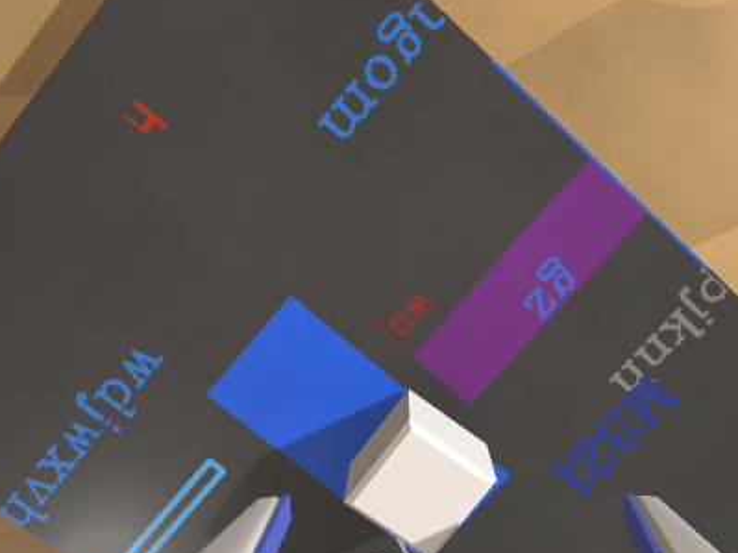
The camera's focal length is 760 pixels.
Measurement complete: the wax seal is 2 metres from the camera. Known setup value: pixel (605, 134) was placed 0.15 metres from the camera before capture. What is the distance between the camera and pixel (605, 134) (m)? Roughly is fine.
0.15
